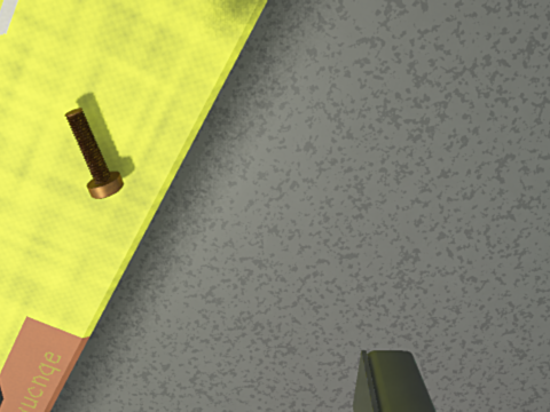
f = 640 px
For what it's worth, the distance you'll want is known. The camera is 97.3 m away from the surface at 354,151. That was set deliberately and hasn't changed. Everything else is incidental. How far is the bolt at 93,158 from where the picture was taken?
16.4 cm
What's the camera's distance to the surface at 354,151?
About 97.3 cm, going by the photo. Is 97.3 m a typo?
